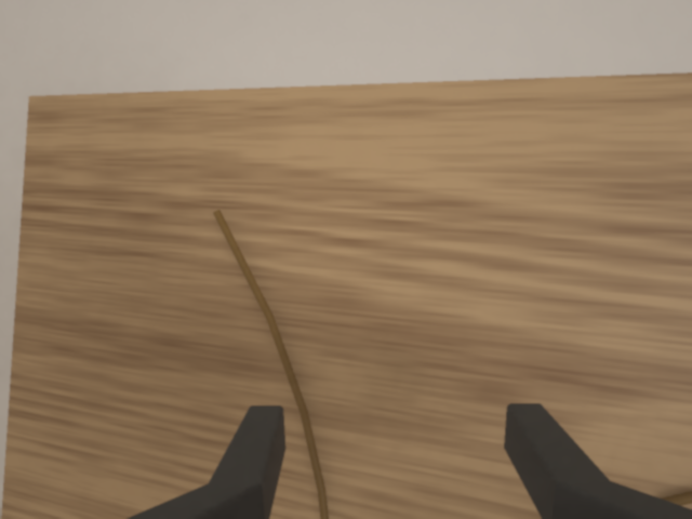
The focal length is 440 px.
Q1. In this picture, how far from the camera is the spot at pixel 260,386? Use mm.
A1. about 174 millimeters

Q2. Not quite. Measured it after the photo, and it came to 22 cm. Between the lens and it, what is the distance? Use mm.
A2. 220 millimeters

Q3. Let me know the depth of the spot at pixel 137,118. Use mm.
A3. about 241 millimeters

